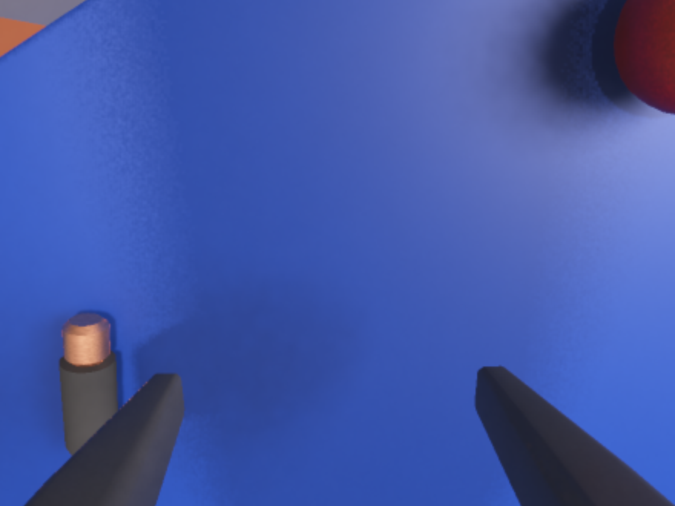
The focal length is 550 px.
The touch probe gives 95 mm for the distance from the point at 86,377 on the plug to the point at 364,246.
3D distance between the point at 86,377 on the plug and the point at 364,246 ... 95 mm.
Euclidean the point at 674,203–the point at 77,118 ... 182 mm.
